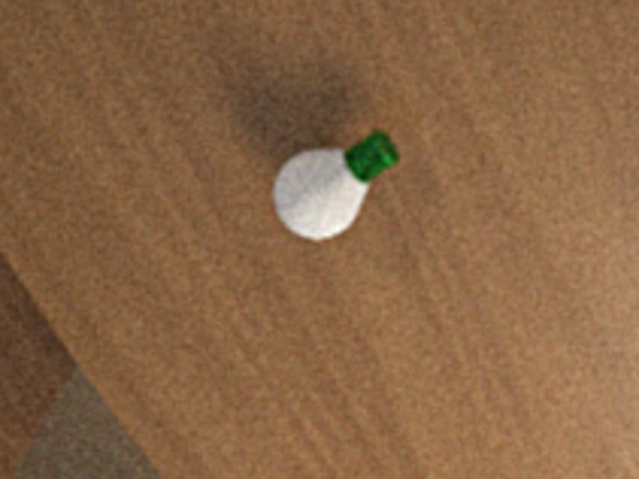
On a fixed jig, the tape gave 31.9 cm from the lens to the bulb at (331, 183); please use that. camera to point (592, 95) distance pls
About 30.6 cm

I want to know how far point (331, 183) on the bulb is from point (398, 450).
About 16.8 cm

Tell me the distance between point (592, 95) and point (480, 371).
About 14.3 cm

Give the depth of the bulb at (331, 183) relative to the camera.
31.9 cm

